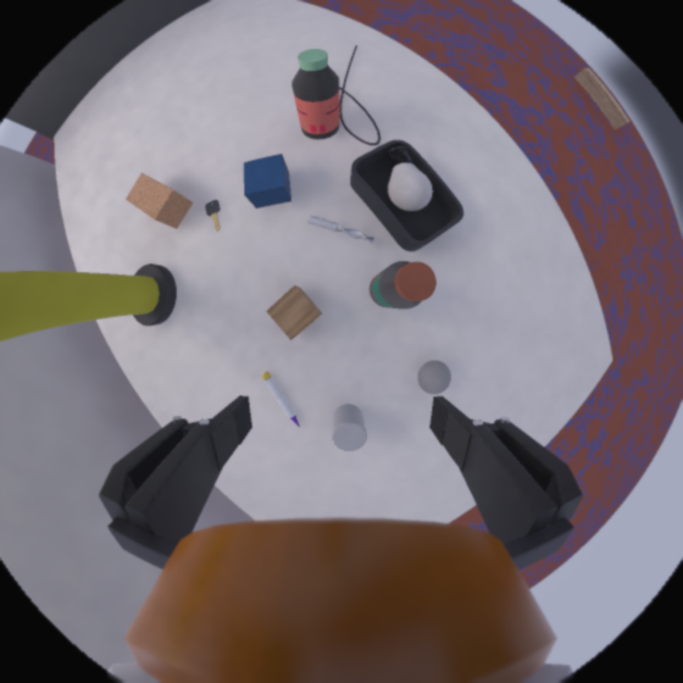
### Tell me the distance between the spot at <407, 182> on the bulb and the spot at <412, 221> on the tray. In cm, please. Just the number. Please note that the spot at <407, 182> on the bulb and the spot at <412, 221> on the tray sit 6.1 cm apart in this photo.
6.1

